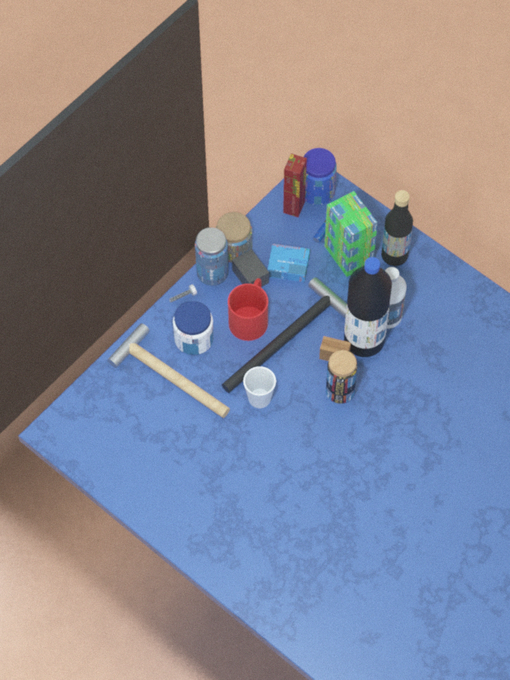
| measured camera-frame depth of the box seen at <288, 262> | 375 cm |
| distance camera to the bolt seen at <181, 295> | 373 cm |
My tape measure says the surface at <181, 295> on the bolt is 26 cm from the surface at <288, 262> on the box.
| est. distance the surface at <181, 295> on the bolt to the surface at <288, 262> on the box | 26 cm |
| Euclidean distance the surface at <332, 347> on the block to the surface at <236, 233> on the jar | 35 cm |
